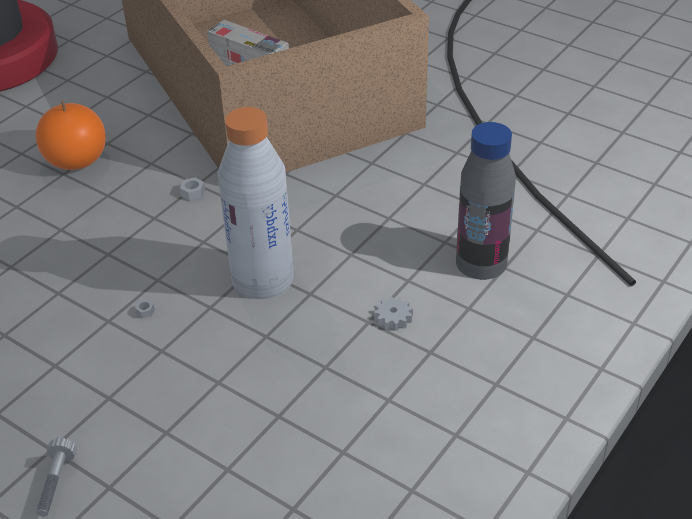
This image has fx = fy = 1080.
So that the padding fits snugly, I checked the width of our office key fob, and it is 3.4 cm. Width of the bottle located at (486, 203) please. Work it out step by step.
Depth ≈ 83.1 cm
Endpoints: (459, 199), (513, 202)
Size in the image = √((513 - 459)² + (202 - 199)²) = 54 px
Physical size = depth · size in the image / focal length = 83.1 · 54 / 1080 = 4.2 cm
